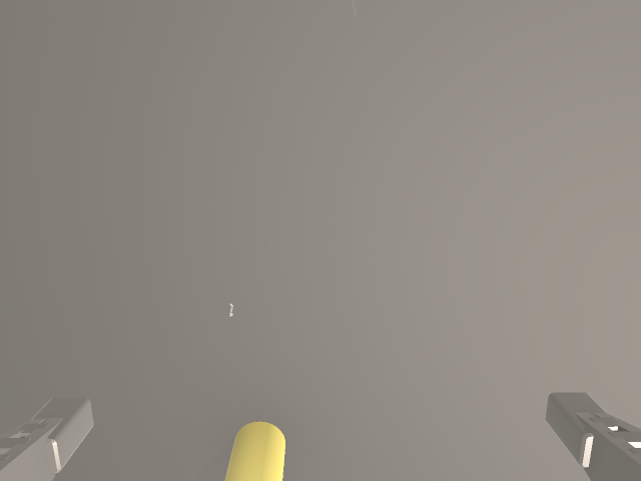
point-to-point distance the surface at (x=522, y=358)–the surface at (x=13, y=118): 22.4 centimeters
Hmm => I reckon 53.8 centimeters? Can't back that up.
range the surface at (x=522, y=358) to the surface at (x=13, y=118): 22.4 centimeters
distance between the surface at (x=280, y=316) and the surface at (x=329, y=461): 7.5 centimeters
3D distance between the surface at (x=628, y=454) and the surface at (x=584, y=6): 15.1 centimeters
